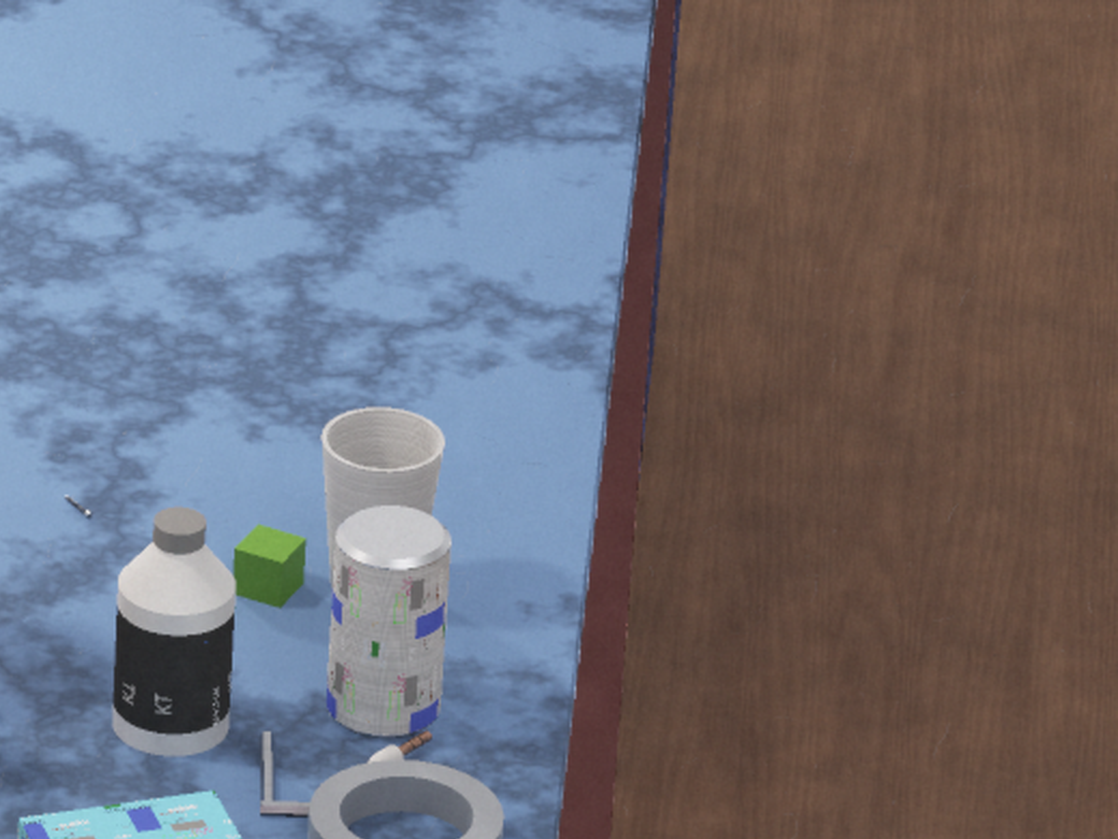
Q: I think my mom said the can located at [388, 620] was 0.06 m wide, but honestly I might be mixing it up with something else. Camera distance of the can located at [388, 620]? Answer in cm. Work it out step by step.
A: Actual size ≈ 6.4 cm
Edges: (332, 618), (444, 625)
Size in the image = √((444 − 332)² + (625 − 618)²) = 112 px
Focal length ≈ 9570 px
Depth = focal length × actual size ÷ size in the image = 9570 × 6.4 ÷ 112 = 546.9 cm
